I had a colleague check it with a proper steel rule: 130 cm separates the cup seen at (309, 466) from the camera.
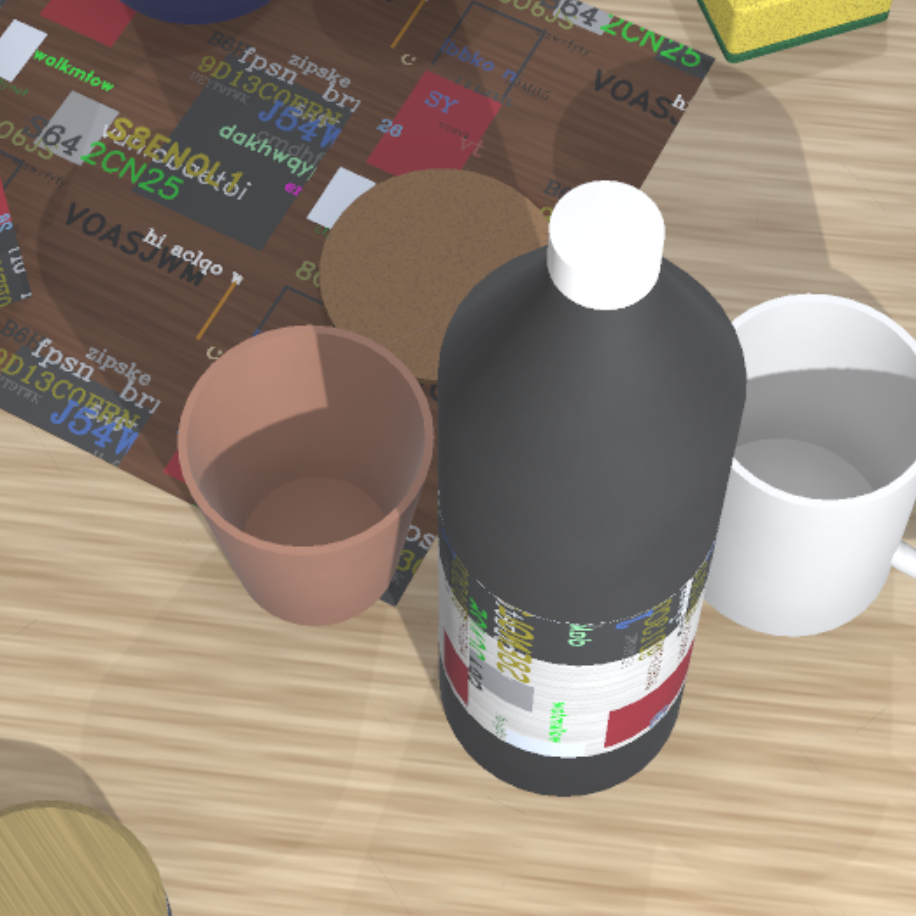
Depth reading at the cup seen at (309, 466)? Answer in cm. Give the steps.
Depth = 130.0 cm, as given
There's nothing to calculate: the depth is 130.0 cm.
